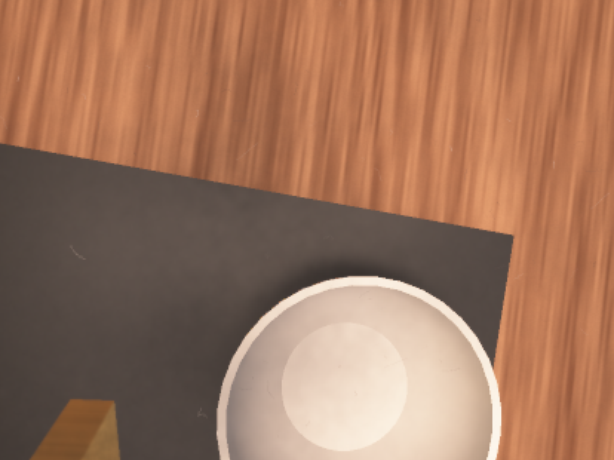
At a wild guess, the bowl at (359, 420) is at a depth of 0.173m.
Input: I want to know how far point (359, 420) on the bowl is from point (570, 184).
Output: 0.137m
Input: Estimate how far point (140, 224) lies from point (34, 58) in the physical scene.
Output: 0.082m
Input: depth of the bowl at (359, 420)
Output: 0.229m
